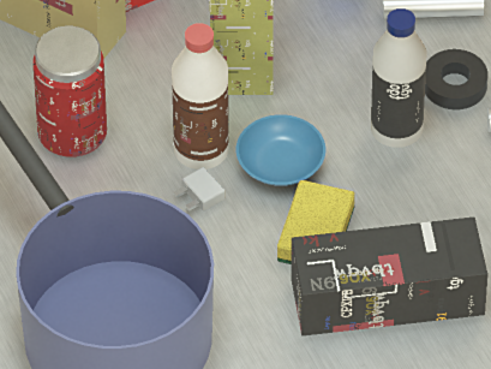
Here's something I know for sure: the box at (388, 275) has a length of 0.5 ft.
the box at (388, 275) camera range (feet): 9.9
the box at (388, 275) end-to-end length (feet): 0.5
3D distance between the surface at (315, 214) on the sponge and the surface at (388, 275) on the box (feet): 0.4
